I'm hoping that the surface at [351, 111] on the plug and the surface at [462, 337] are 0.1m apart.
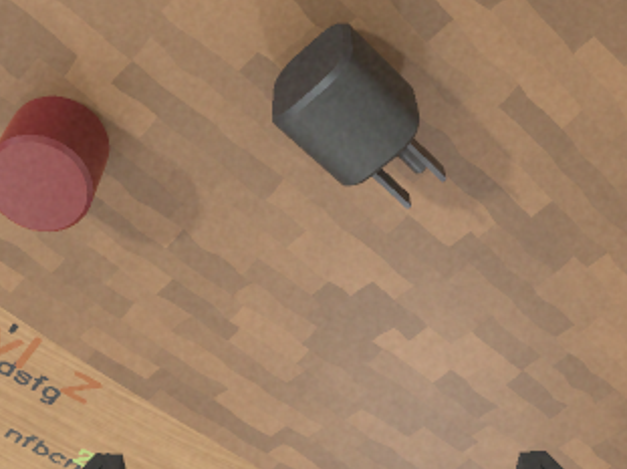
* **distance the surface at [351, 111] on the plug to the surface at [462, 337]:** 0.12m
